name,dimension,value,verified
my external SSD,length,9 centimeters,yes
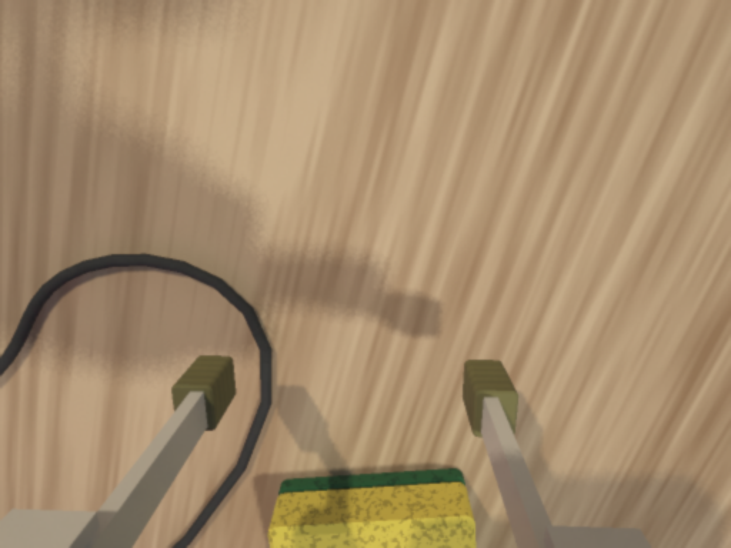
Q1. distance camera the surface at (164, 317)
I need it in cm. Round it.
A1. 15

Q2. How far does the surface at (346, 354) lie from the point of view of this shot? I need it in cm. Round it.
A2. 16

